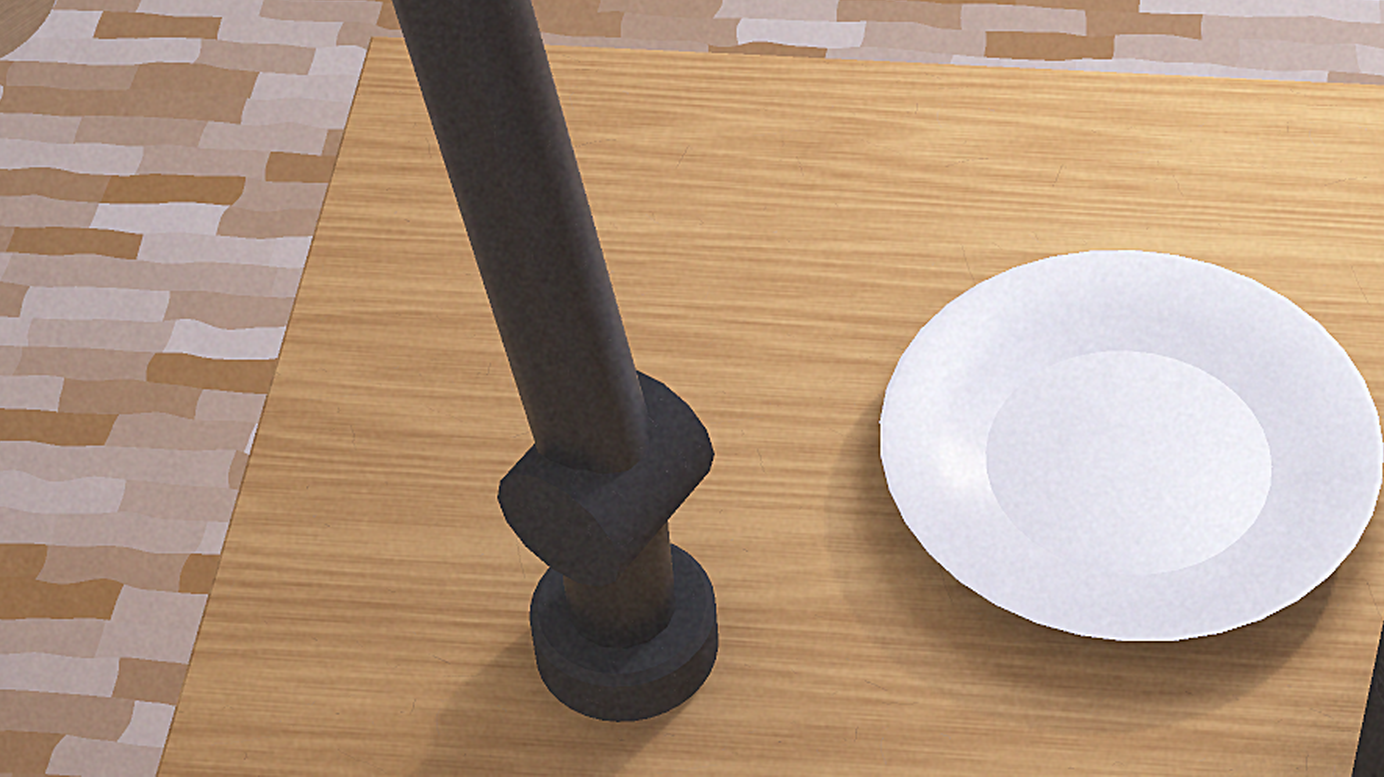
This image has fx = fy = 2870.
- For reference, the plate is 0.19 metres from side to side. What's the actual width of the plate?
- No need to estimate: it's 0.19 metres.
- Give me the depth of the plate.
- It's 1.1 metres away.
